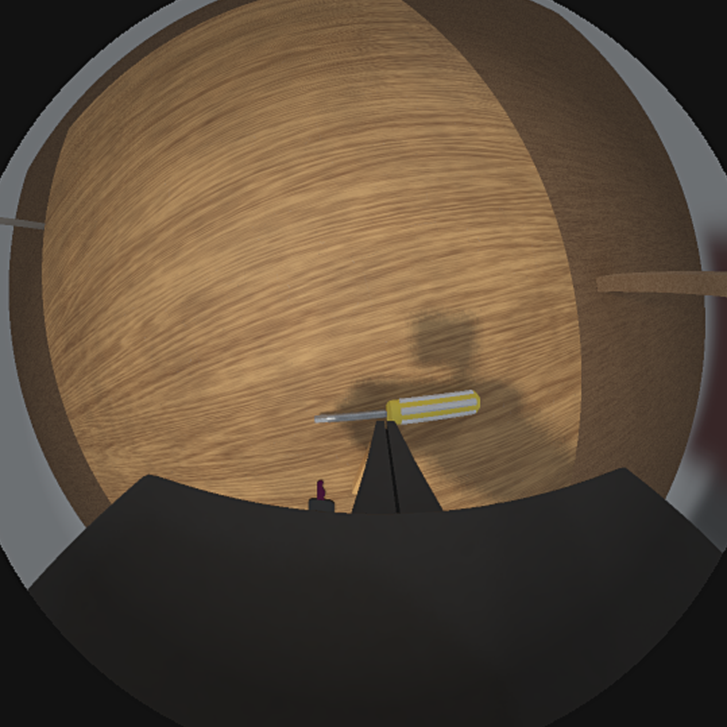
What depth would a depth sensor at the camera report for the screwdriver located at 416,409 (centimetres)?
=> 17.7
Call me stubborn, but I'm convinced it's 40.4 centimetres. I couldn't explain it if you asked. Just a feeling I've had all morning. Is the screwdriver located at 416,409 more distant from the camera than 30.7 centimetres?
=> no
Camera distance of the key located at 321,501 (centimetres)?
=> 21.2
